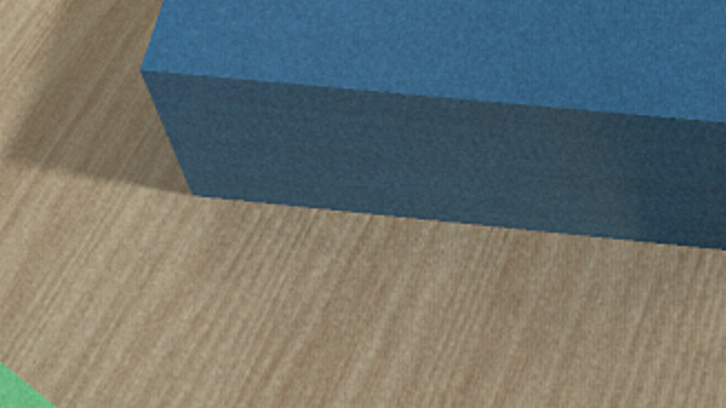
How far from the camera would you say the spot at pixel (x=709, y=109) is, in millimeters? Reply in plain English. Its depth is about 182 millimetres.
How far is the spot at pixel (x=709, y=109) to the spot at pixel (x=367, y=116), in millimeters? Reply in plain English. About 59 millimetres.
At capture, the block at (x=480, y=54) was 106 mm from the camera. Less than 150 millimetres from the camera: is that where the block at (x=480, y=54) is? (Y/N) Y.
